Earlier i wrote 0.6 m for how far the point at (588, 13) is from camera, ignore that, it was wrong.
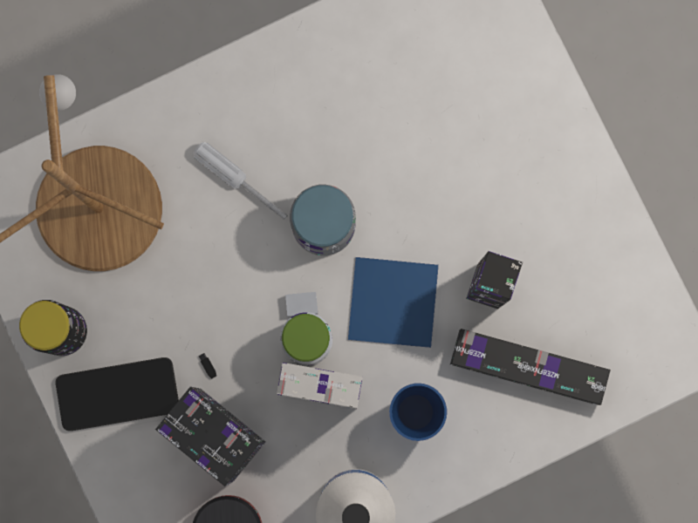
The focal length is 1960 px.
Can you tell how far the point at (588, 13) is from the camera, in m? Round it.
3.1 m

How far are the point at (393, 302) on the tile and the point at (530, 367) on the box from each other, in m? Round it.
0.2 m

